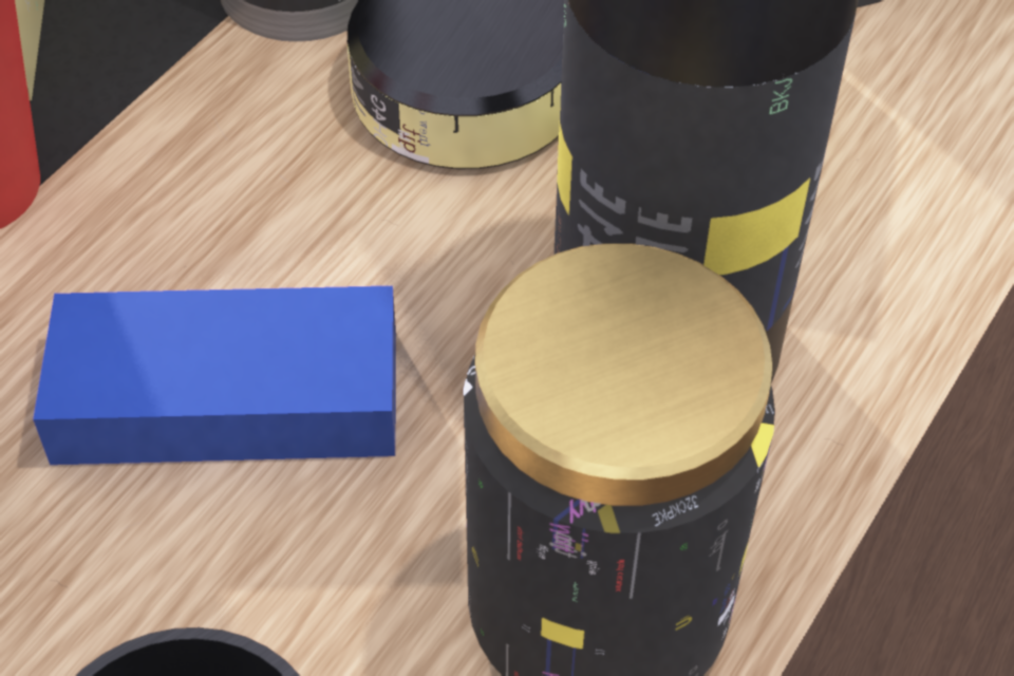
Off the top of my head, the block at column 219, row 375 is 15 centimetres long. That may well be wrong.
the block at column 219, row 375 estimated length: 11 centimetres
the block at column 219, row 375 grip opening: 5 centimetres
